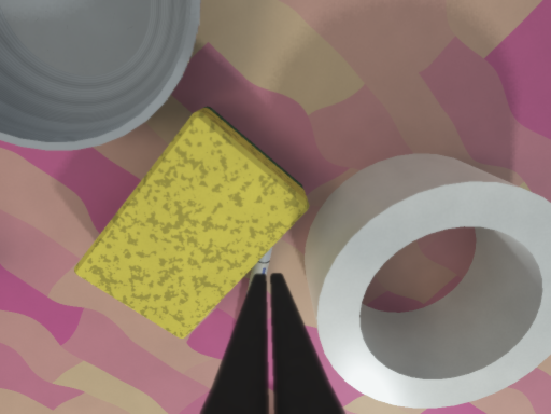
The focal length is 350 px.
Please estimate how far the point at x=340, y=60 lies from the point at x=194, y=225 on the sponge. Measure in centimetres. About 9.7 centimetres apart.
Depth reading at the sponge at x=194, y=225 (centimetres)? Its depth is about 15 centimetres.
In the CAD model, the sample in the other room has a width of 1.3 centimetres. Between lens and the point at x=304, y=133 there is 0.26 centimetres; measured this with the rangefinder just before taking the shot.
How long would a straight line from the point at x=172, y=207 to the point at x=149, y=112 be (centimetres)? Looks like 4.1 centimetres.
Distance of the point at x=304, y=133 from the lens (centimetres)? That 0.26 centimetres doesn't fit this picture. I'd estimate 16.5 centimetres.
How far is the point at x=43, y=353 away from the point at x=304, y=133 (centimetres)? About 19.7 centimetres.
